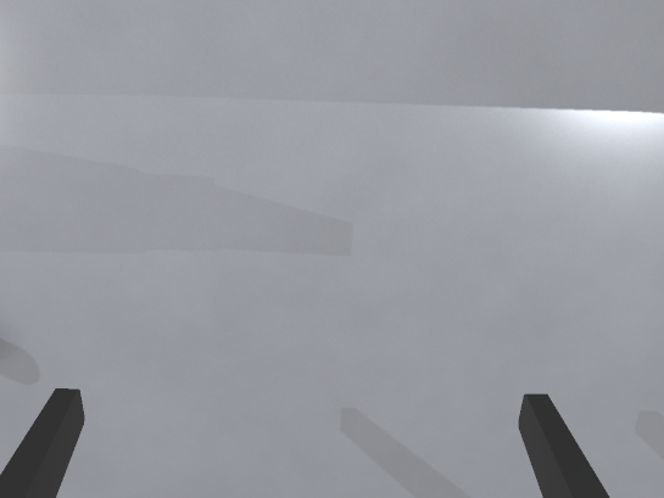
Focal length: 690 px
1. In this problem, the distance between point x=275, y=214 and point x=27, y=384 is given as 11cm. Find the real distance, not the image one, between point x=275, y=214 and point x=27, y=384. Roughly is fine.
11cm.
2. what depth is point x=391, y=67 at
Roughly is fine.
19cm.
